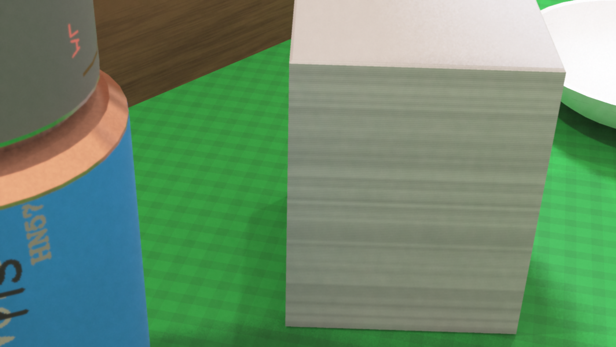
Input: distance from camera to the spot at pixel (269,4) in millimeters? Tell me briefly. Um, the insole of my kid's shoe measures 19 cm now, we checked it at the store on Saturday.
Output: 479 mm from the camera.
